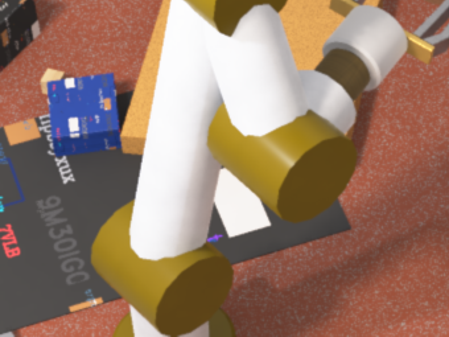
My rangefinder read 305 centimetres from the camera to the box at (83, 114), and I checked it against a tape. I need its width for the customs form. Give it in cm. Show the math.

Distance from the camera ≈ 305.0 cm (given)
Endpoints: (50, 119), (118, 110)
Apparent size = √((118 - 50)² + (119 - 110)²) = 69 px
Focal length ≈ 2890 px
Actual size = distance from the camera · apparent size / focal length = 305.0 · 69 / 2890 = 7.3 cm
